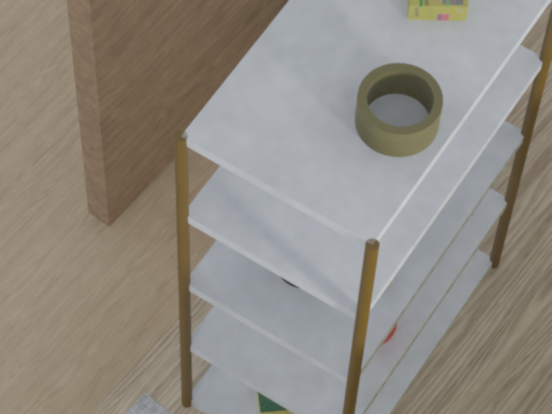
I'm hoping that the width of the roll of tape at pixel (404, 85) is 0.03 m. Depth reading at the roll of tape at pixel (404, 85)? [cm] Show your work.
Actual size ≈ 9.5 cm
Opposite edges: (356, 102), (440, 117)
Apparent size = √((440 - 356)² + (117 - 102)²) = 85 px
Focal length ≈ 2030 px
Distance = focal length · actual size / apparent size = 2030 · 9.5 / 85 = 226.9 cm
